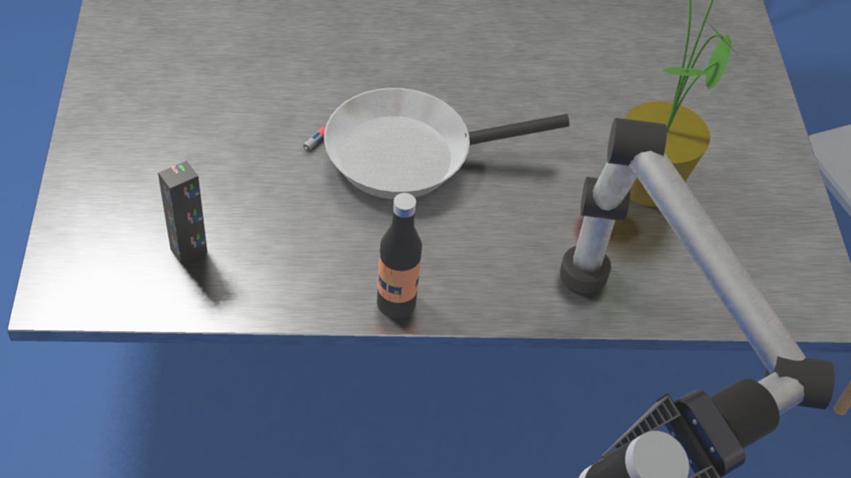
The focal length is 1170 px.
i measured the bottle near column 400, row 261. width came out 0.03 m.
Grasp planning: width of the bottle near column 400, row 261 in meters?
0.03
